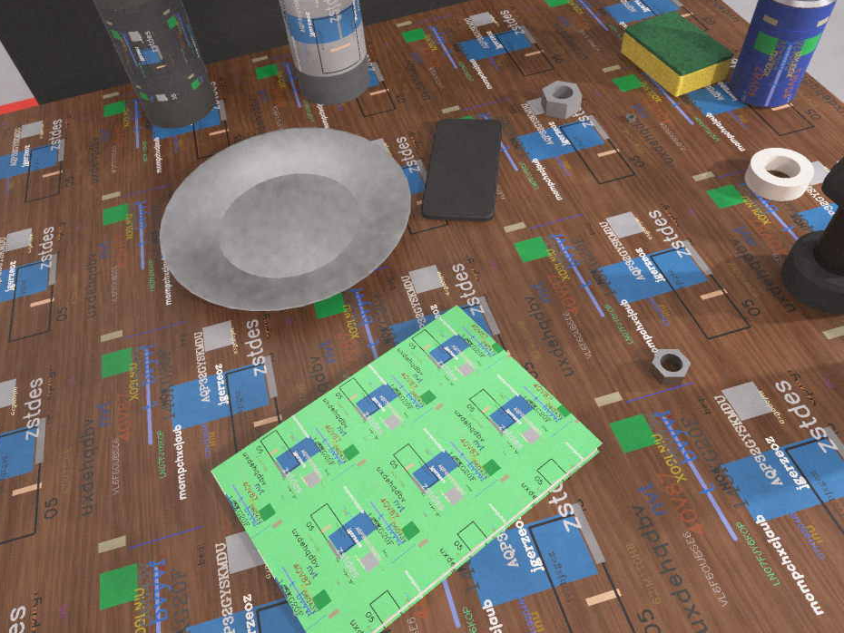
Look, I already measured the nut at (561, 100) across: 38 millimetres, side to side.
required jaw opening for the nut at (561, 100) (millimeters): 38
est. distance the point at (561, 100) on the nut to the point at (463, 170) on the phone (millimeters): 133
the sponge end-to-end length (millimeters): 105
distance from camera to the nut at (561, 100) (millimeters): 688
